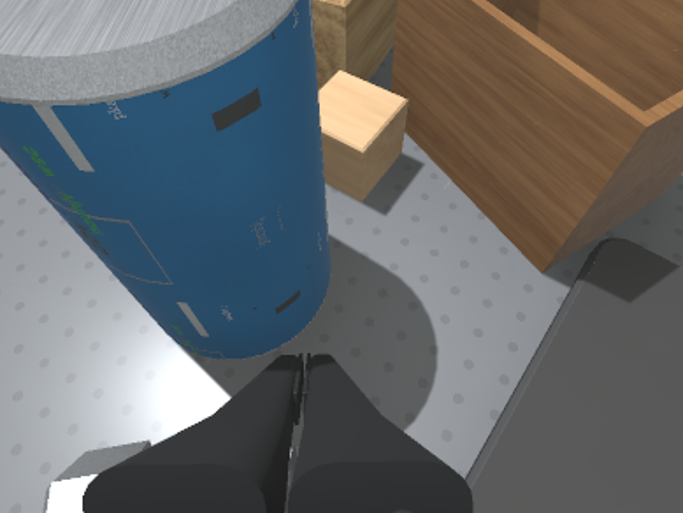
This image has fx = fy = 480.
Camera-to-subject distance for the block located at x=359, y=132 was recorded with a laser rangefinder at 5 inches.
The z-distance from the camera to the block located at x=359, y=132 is 5 inches.
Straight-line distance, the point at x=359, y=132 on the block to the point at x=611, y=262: 3 inches.
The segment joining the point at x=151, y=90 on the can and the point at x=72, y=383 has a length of 4 inches.
